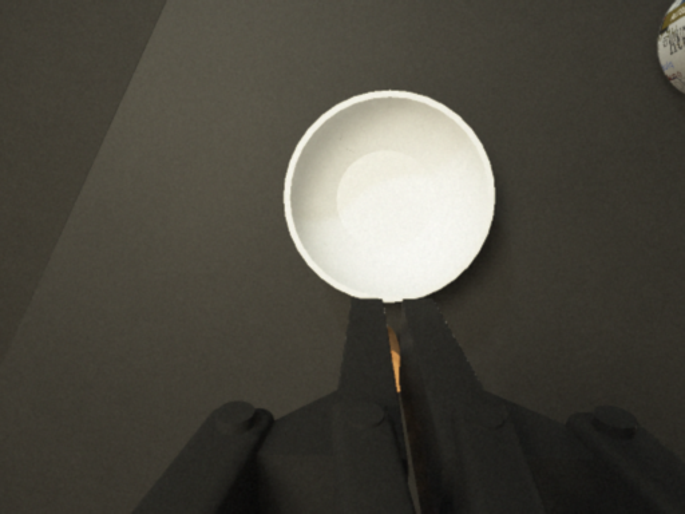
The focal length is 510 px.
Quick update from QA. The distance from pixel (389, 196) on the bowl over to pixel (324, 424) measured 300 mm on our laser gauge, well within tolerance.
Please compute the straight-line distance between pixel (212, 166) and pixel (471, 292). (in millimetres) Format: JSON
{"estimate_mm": 213}
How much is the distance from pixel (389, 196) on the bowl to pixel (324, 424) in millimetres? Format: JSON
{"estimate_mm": 300}
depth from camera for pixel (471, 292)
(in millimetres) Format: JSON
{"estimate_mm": 374}
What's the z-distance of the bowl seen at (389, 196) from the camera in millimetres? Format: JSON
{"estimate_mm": 365}
